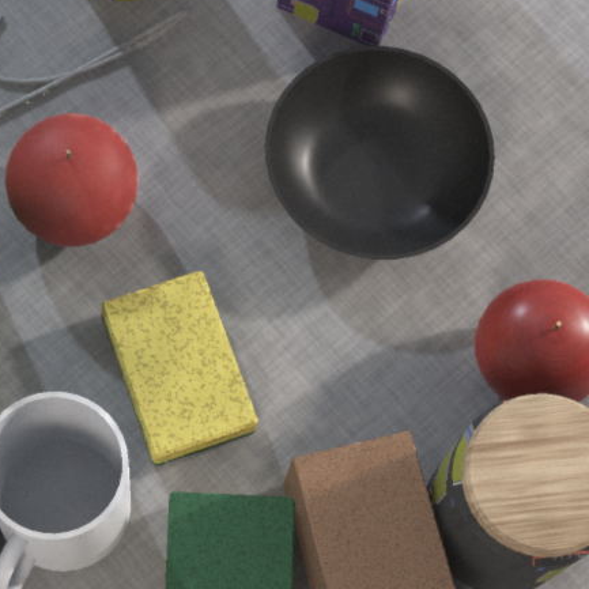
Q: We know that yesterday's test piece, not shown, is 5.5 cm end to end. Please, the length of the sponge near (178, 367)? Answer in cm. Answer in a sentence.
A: That's around 9.9 cm.
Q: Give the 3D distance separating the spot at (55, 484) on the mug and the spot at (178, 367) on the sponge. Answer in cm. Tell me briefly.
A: Estimated: 9.8 cm.
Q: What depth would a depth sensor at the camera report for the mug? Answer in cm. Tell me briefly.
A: Looks like 103 cm.
